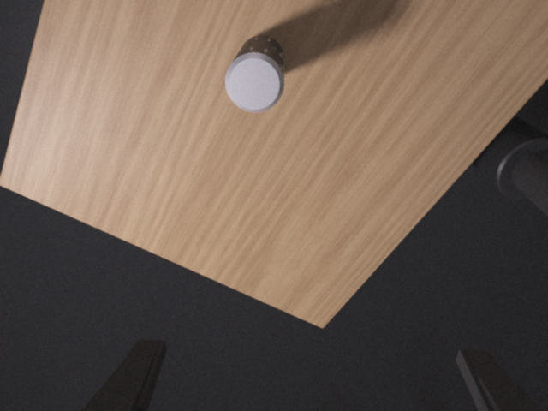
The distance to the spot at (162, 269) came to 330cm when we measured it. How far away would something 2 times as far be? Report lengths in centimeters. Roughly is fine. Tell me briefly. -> Going by the figure you gave, it's 660cm.
